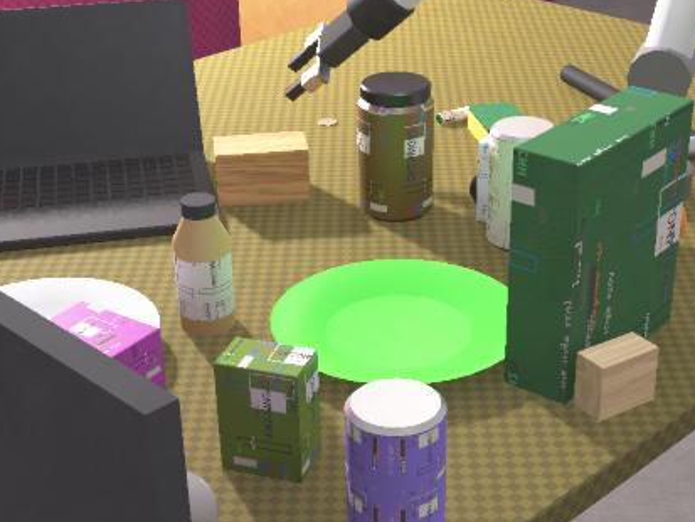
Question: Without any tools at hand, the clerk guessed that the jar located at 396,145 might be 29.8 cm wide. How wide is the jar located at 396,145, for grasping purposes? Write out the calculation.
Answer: Distance ~ 133.6 cm
Edges: (359, 146), (433, 146)
Size in the image = 433 - 359 = 74 px
Focal length ~ 1300 px
Actual size = distance * size in the image / focal length = 133.6 * 74 / 1300 = 7.6 cm
